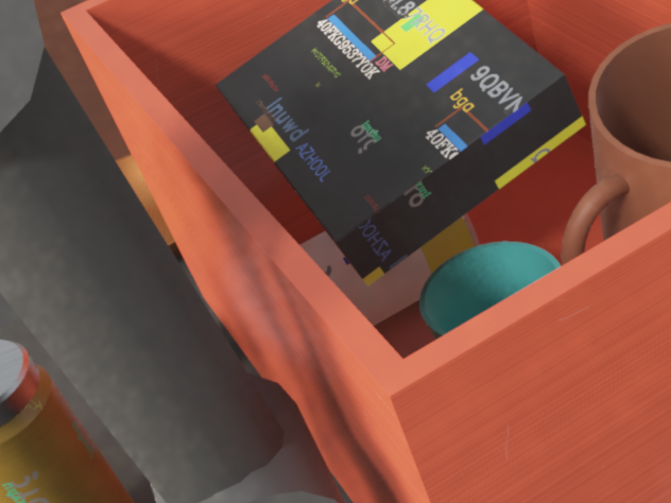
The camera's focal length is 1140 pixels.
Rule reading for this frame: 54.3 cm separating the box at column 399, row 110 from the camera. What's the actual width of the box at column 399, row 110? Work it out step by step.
Depth ≈ 54.3 cm (as stated)
Edge pixels: (291, 185), (505, 27)
Apparent size = √((505 - 291)² + (185 - 27)²) = 266 px
Actual size = depth · apparent size / focal length = 54.3 · 266 / 1140 = 12.7 cm
